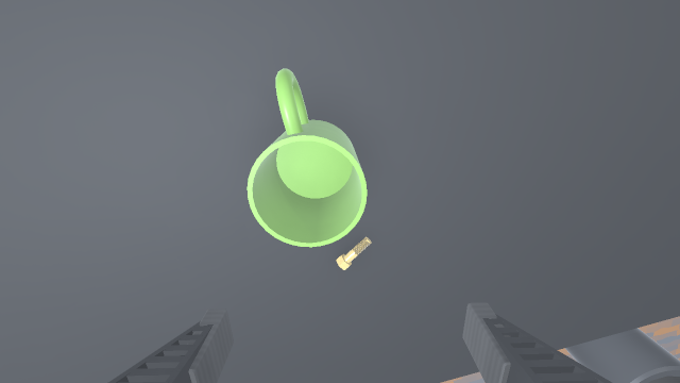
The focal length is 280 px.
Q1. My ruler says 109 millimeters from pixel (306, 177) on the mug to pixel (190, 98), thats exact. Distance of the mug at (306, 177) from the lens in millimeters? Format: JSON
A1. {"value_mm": 239}

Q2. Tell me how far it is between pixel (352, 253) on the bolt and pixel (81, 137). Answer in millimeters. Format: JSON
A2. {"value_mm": 246}

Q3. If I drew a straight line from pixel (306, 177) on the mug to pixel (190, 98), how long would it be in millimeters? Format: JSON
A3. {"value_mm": 109}

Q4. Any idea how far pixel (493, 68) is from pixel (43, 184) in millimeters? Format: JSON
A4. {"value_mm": 385}

